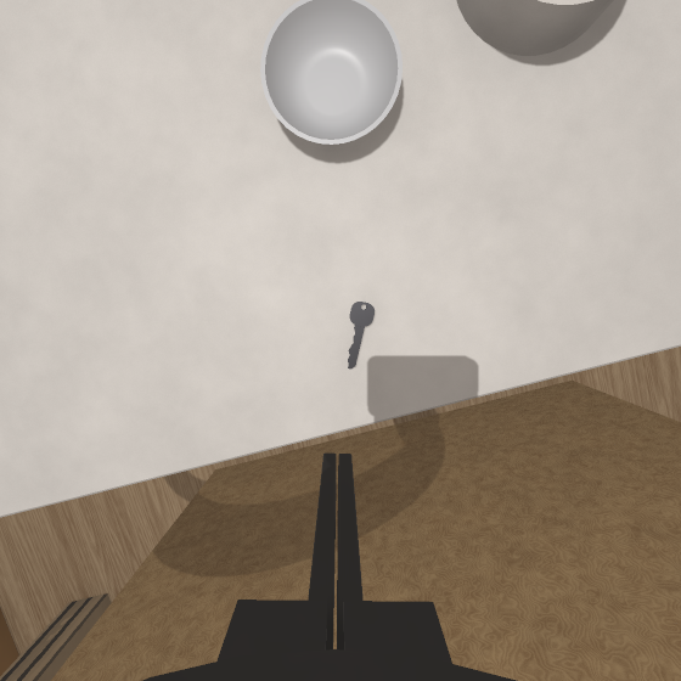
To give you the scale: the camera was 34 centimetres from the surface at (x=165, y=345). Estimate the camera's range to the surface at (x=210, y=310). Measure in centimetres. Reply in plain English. That's 33.5 centimeters.
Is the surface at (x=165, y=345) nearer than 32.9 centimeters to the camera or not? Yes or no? No.
